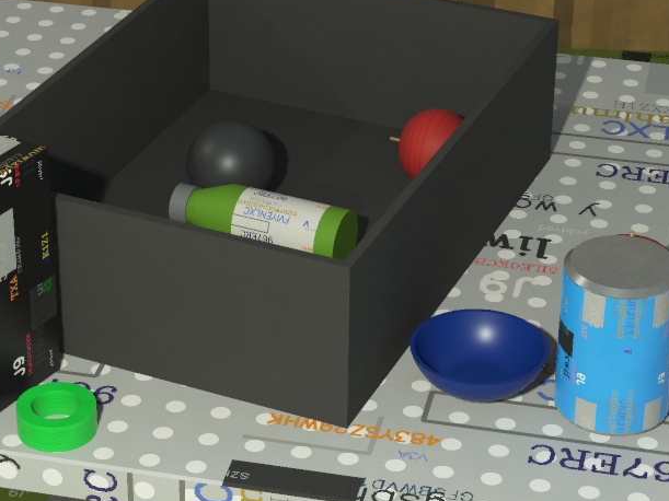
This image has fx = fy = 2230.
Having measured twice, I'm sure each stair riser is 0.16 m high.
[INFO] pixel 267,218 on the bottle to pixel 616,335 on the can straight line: 0.3 m
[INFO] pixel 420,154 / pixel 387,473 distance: 0.3 m
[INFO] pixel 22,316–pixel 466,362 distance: 0.3 m
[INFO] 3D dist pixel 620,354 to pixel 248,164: 0.4 m
